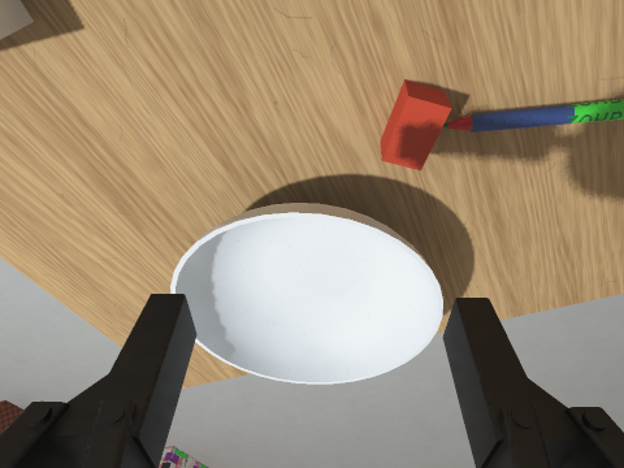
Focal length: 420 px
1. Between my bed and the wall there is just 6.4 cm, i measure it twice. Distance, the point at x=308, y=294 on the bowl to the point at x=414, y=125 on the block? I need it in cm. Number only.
16.2
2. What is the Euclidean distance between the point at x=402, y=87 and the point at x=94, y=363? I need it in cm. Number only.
230.3
